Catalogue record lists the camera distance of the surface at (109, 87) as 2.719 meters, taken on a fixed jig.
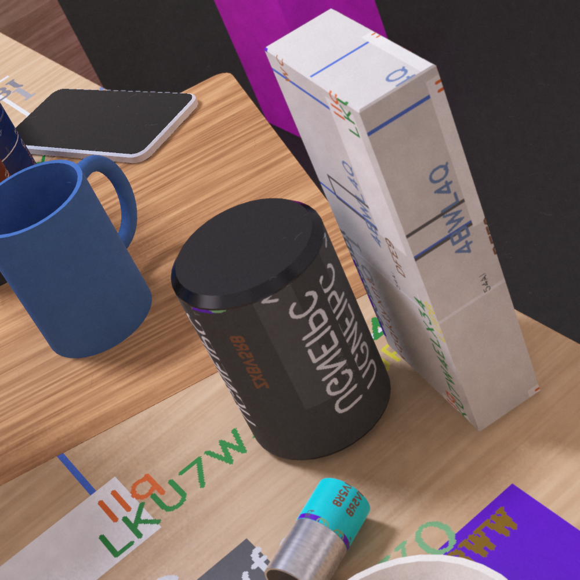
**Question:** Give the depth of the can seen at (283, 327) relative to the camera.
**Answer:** The camera is 0.448 meters from the can seen at (283, 327).

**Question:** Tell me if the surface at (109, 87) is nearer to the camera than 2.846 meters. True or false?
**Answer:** True.

